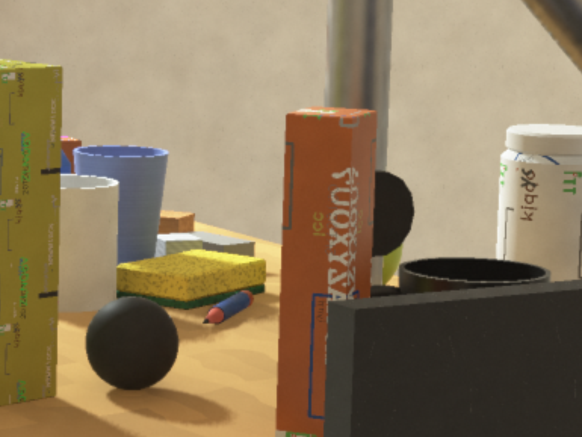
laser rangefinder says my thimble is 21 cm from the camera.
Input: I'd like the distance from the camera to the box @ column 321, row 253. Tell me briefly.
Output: Somewhere near 132.9 cm.
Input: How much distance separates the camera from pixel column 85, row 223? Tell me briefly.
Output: It's 171.6 cm away.
